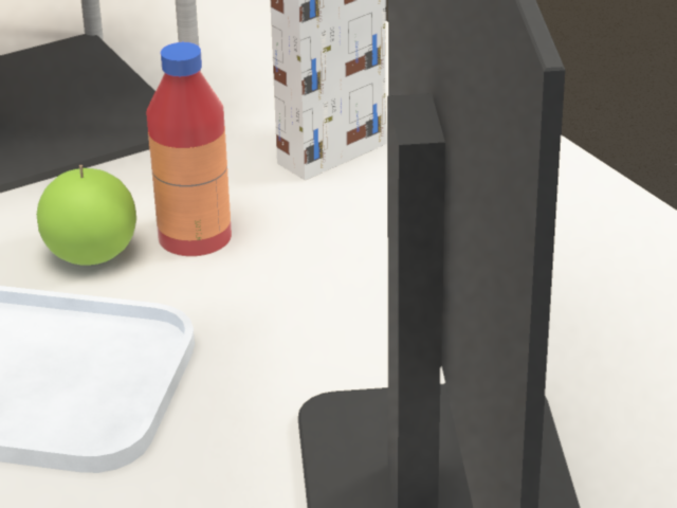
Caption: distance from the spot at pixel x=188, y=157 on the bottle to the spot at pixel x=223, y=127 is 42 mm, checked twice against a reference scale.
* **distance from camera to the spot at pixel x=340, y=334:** 1426 mm
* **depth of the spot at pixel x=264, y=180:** 1633 mm
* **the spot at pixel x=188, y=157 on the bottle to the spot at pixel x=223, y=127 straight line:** 42 mm
